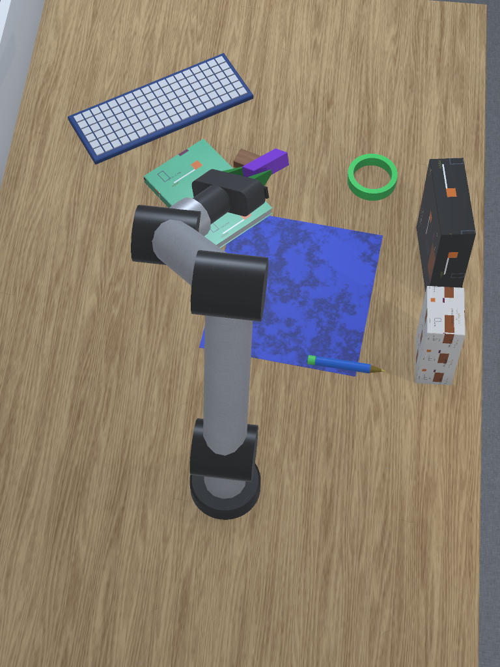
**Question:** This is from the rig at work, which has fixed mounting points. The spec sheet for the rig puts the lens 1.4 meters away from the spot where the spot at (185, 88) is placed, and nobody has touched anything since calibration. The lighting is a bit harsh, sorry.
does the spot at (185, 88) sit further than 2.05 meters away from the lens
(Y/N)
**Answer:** N

